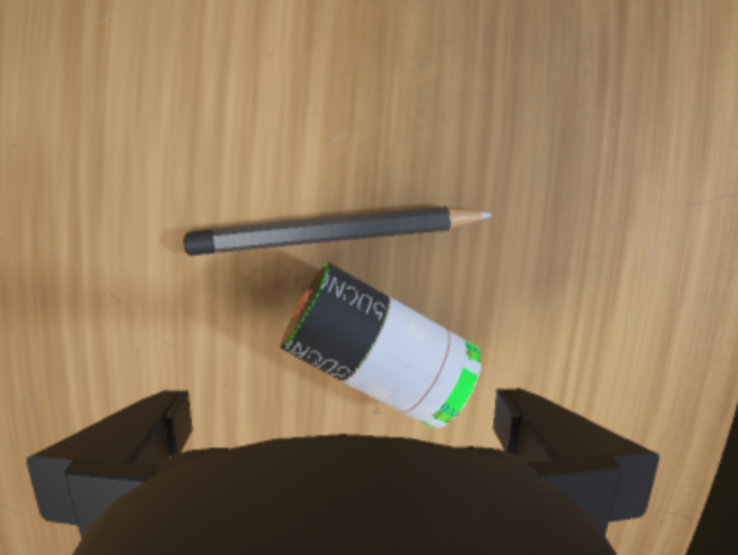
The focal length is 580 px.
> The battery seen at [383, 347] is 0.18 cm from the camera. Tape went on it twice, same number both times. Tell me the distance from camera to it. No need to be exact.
It looks closer to 0.18 m, so I'd double-check that 0.18 cm.
